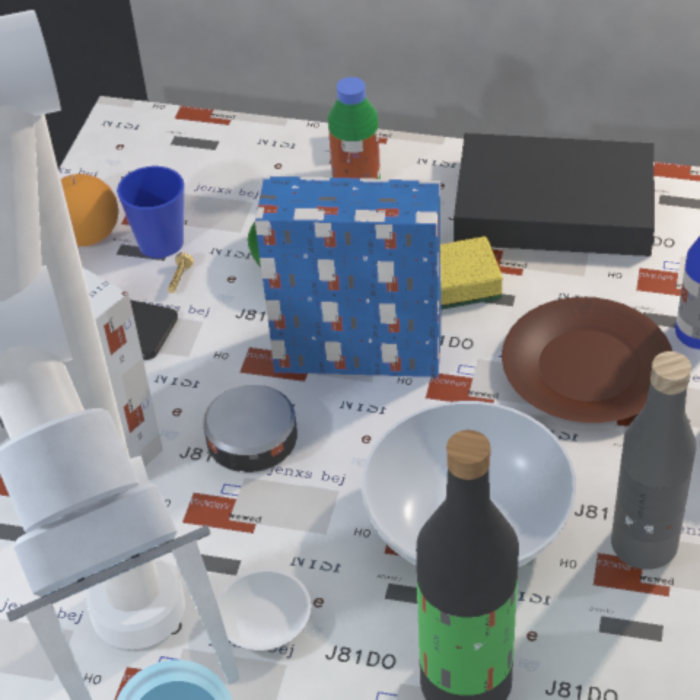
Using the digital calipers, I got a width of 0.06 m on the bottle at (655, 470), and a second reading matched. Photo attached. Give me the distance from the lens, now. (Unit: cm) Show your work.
True size = 6.0 cm (from the question)
Edge pixels: (622, 454), (691, 466)
Size in the image = sqrt((691 - 622)**2 + (466 - 454)**2) = 70 px
Focal length ~ 1510 px
Distance = focal length * true size / size in the image = 1510 * 6.0 / 70 = 129.4 cm
